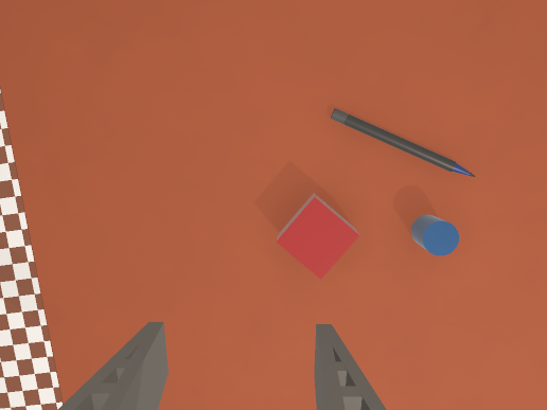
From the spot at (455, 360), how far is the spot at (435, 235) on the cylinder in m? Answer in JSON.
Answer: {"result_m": 0.146}
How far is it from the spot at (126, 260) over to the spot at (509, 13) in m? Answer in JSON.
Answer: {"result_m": 0.432}
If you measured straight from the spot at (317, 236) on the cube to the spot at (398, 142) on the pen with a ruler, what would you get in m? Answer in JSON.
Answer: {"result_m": 0.119}
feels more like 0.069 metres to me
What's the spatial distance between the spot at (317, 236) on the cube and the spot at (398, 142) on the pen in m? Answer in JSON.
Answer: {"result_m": 0.119}
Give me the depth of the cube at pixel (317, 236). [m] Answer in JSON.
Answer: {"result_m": 0.418}
